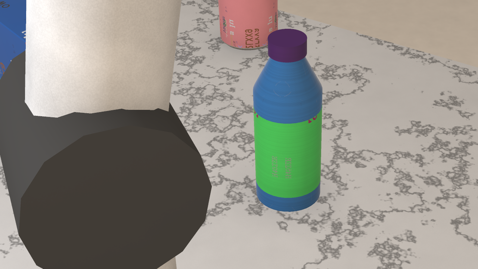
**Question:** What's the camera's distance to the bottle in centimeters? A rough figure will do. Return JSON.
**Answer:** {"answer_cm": 63}

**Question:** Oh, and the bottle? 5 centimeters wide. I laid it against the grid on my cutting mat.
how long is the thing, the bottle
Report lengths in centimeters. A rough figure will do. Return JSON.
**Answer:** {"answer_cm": 14}

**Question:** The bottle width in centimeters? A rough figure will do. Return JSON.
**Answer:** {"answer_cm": 5}

